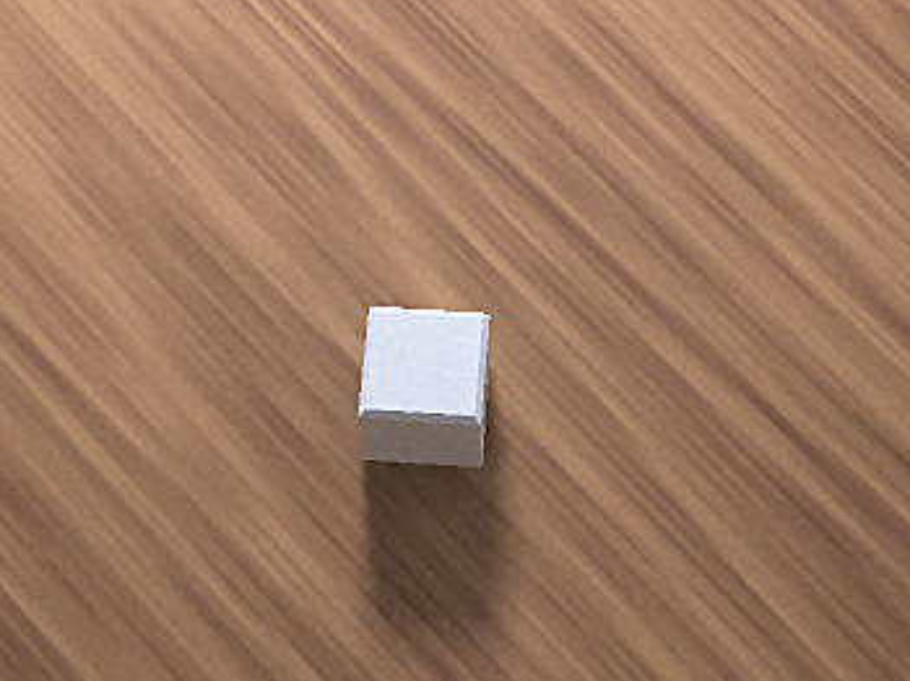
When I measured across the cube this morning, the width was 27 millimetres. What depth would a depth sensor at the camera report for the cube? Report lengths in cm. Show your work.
Real size ~ 2.7 cm (your figure)
Endpoints: (363, 382), (488, 391)
Size in the image = sqrt((488 - 363)**2 + (391 - 382)**2) = 125 px
Focal length ~ 3180 px
Distance = focal length * real size / size in the image = 3180 * 2.7 / 125 = 68.7 cm
